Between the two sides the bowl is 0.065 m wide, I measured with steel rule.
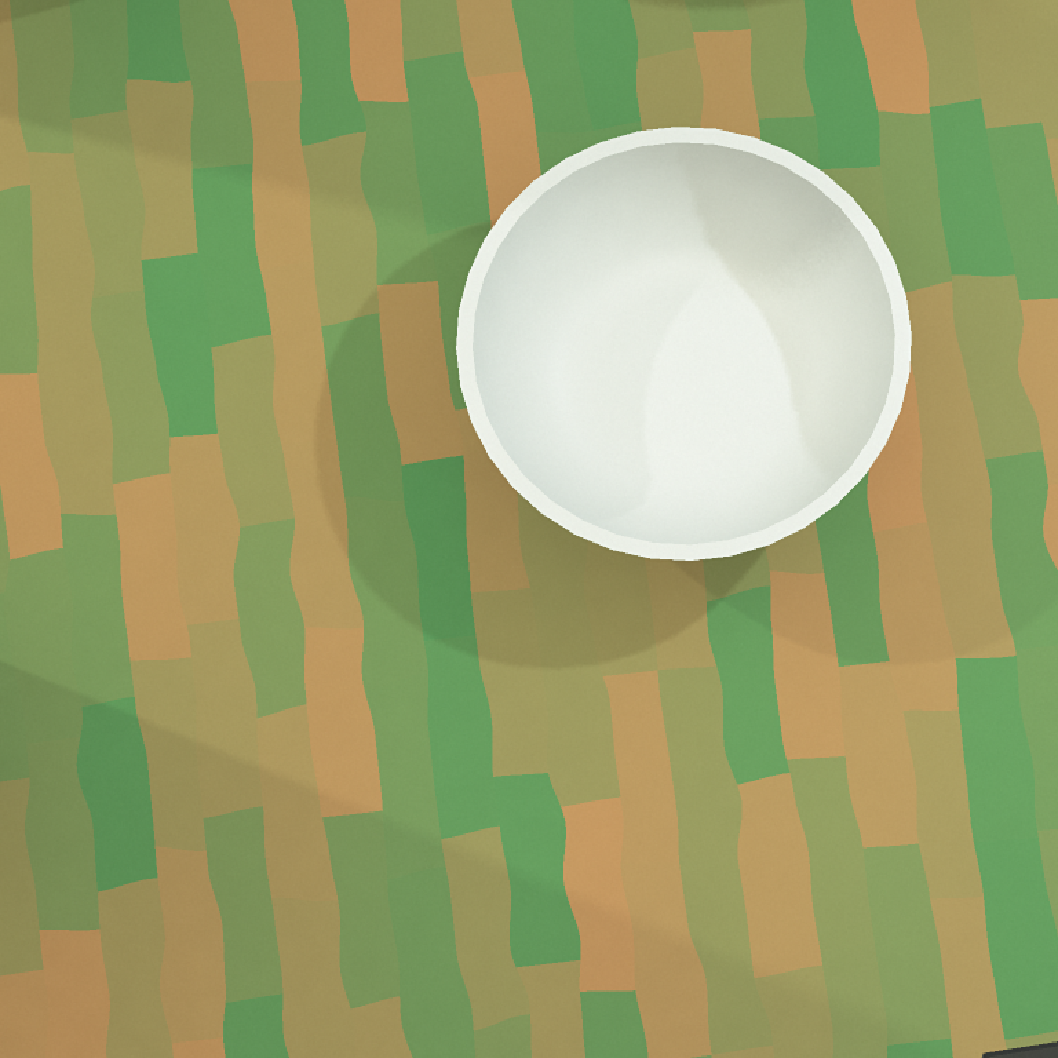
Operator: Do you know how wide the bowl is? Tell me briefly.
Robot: The physical width of the bowl comes out to 0.065 m.
